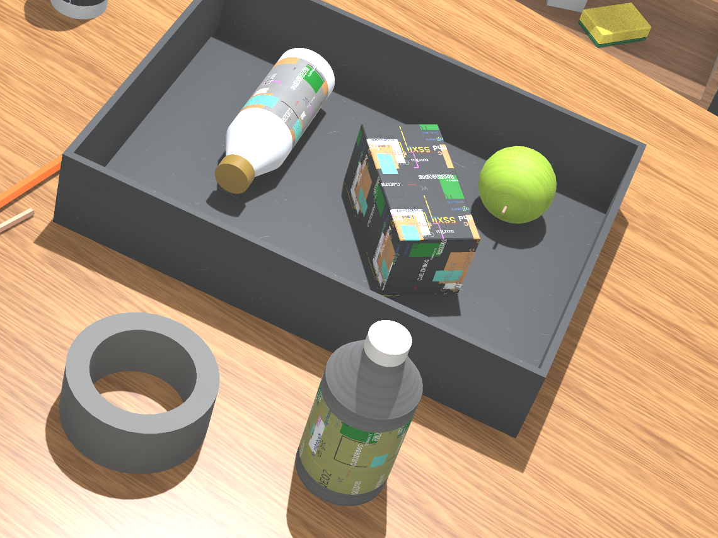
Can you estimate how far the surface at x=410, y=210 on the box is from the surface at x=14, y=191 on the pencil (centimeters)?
31.2
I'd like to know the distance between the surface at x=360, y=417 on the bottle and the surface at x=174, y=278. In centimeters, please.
25
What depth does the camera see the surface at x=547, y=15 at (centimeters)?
250.6
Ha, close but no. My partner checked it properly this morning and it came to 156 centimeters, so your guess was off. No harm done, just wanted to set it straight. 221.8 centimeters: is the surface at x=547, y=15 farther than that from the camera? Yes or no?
no
